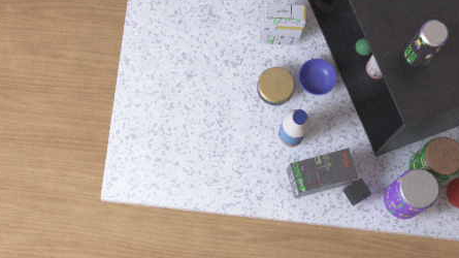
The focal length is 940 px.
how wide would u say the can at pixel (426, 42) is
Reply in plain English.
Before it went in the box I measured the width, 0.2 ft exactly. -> 0.2 ft
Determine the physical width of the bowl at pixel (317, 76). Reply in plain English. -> 0.3 ft wide.
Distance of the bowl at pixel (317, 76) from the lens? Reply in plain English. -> That's 8.1 ft.
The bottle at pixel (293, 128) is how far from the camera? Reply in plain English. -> Depth: 7.5 ft.
